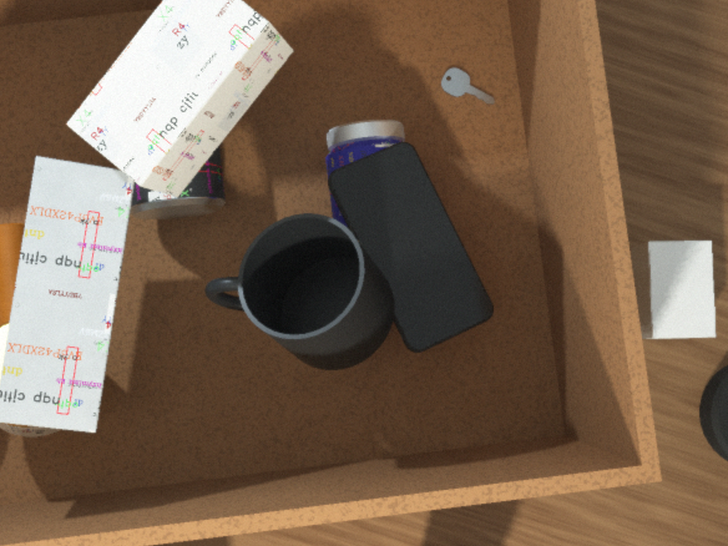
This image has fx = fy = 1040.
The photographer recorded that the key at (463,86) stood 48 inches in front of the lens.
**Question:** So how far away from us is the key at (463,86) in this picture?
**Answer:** 48 inches

